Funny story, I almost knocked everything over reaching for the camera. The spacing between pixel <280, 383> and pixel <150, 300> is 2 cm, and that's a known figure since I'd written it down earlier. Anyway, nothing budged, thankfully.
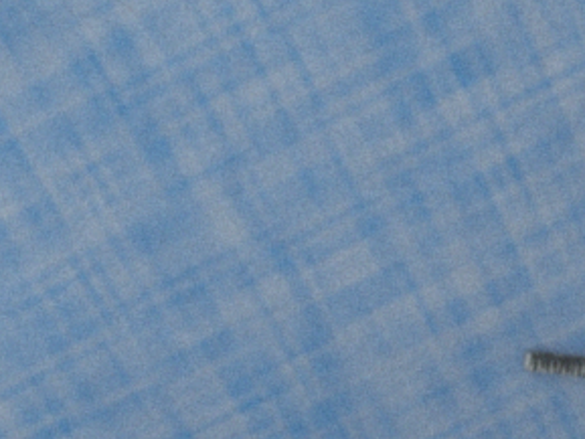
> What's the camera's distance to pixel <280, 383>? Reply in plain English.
That's 13.3 cm.
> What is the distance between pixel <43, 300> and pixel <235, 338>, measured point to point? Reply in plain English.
2.5 cm
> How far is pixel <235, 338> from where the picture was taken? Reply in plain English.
The camera is 13.2 cm from pixel <235, 338>.
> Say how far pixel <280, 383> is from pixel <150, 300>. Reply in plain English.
According to the information above, 2 cm.
